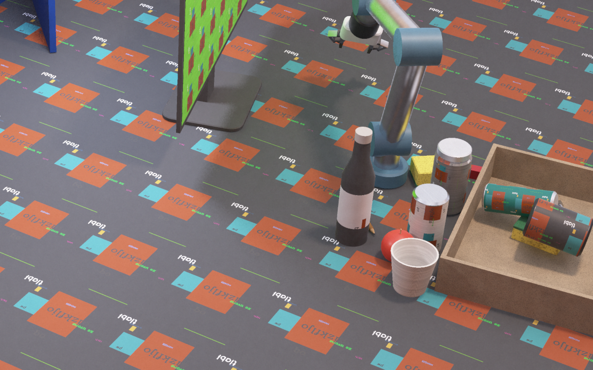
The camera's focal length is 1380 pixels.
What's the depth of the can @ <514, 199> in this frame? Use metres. The can @ <514, 199> sits 2.56 meters from the camera.
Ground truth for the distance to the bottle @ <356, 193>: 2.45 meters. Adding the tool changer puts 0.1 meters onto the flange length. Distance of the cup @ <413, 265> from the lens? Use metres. The distance between the lens and the cup @ <413, 265> is 2.45 meters.
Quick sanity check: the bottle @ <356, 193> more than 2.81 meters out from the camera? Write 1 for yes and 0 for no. 0
